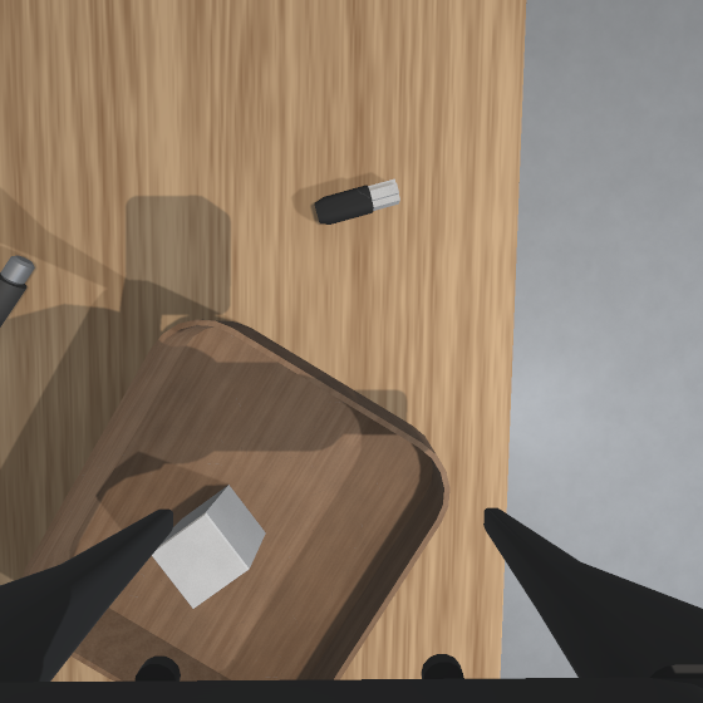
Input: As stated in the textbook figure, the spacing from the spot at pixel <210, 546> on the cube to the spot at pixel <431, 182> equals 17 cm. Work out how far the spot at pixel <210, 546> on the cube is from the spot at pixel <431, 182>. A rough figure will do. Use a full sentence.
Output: A string stretched from the spot at pixel <210, 546> on the cube to the spot at pixel <431, 182> would measure 17 cm.
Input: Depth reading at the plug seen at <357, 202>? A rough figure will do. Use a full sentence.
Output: Measured from the camera, the plug seen at <357, 202> is 16 cm away.
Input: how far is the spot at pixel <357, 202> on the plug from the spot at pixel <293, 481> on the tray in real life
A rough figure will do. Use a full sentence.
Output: The segment joining the spot at pixel <293, 481> on the tray and the spot at pixel <357, 202> on the plug has a length of 12 cm.
